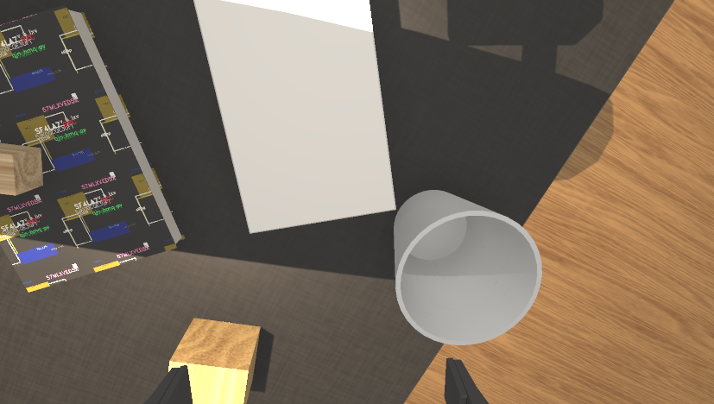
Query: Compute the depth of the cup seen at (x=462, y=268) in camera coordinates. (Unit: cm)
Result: 32.4
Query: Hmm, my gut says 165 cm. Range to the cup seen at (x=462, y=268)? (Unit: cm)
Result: 32.4
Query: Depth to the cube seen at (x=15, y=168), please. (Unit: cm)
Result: 26.4
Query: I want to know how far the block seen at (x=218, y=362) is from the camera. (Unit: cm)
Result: 30.7
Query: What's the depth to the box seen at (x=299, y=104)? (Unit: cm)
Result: 21.8
